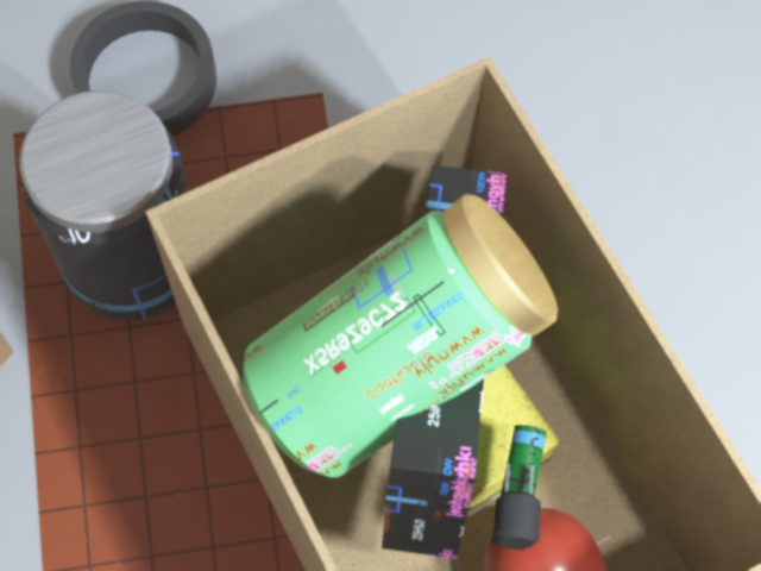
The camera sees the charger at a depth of 30 inches.
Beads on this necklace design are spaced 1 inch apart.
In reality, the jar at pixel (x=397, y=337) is 3 inches wide.
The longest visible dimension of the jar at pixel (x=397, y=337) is 6 inches.
